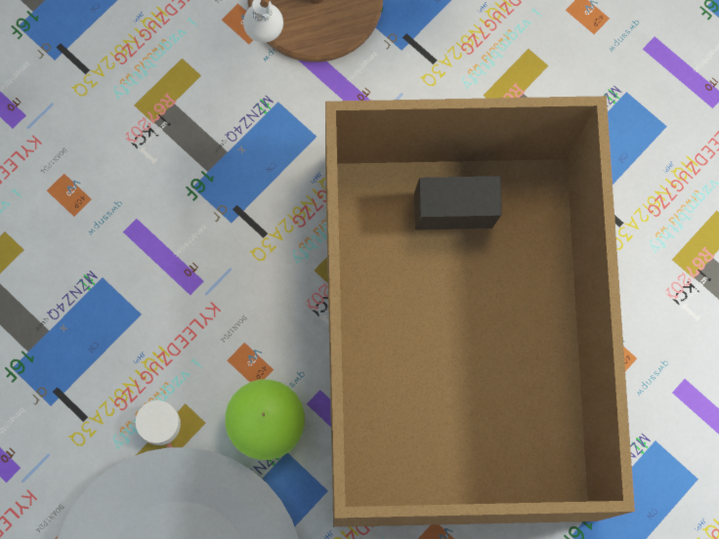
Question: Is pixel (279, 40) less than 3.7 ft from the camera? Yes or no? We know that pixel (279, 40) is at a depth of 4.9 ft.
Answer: No.

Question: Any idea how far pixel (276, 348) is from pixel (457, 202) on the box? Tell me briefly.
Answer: It comes to 0.8 ft.

